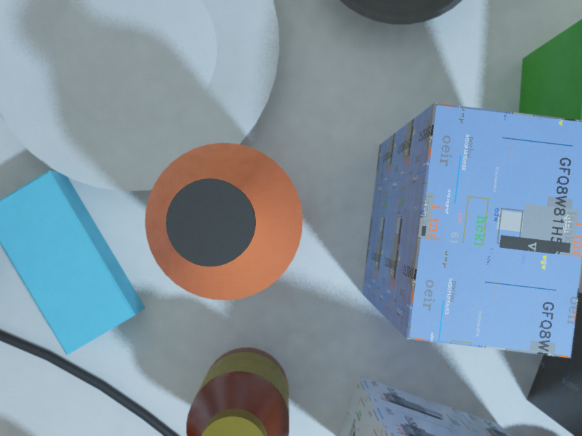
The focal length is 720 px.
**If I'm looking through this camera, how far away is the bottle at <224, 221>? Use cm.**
24.4

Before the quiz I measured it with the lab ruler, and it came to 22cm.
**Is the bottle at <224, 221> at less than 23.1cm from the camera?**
yes

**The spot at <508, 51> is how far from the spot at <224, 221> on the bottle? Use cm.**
23.1

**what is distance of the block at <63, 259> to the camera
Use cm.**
35.3

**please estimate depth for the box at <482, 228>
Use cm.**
24.2

